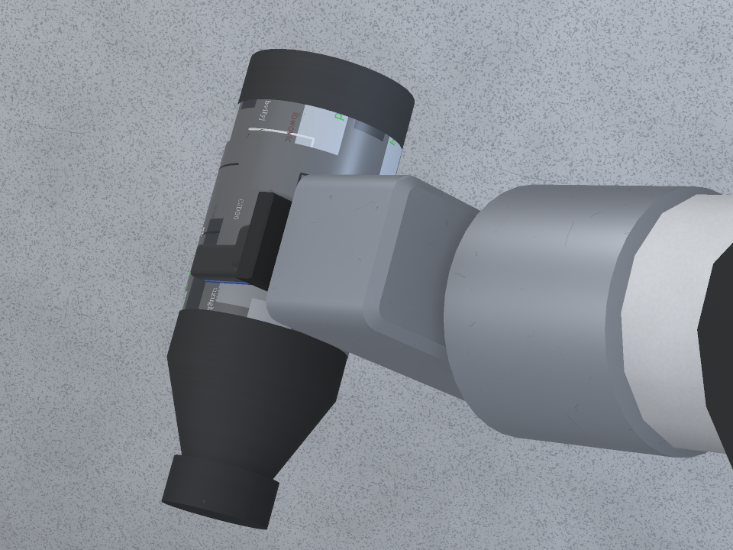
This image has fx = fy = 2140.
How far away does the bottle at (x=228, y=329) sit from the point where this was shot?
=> 57.4 cm
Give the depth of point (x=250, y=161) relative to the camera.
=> 58.6 cm
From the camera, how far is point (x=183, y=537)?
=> 127.2 cm
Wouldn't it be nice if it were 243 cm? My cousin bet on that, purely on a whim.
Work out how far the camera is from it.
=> 127.2 cm
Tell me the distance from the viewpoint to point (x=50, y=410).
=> 126.5 cm
